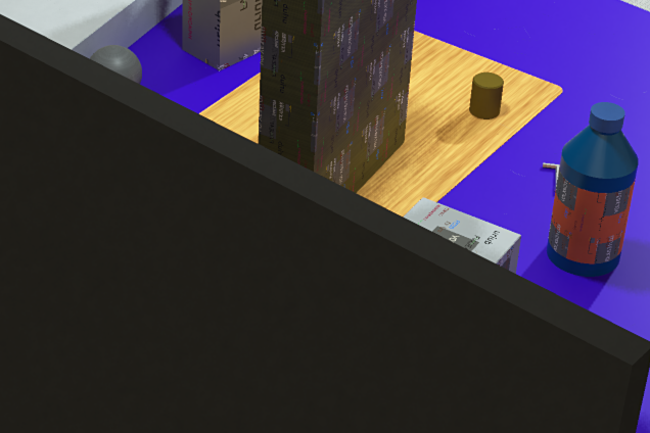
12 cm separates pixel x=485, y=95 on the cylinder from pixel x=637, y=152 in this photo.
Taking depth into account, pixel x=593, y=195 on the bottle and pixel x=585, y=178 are 1.3 cm apart.
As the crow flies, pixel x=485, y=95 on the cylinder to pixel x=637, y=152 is 12 cm.
